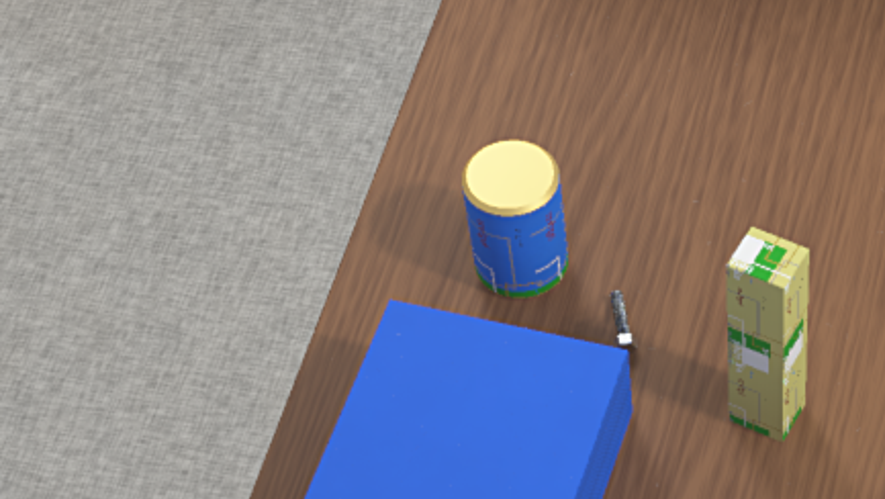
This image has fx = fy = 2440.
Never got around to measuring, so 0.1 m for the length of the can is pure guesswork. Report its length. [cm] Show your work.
Depth ≈ 188.1 cm
Opposite edges: (506, 141), (525, 297)
Size in the image = √((525 - 506)² + (297 - 141)²) = 157 px
True size = depth × size in the image / focal length = 188.1 × 157 / 2440 = 12.1 cm
